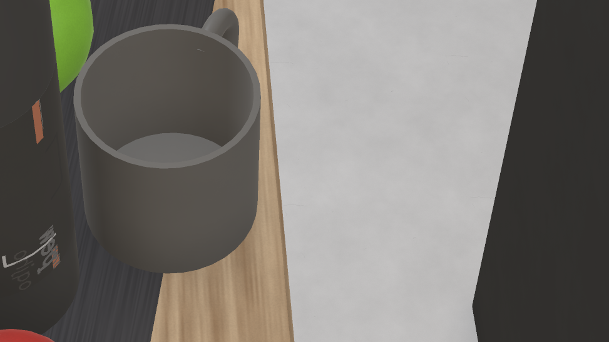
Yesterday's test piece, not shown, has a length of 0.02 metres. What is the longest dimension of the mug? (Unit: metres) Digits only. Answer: 0.112
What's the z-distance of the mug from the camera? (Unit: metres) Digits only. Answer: 0.813
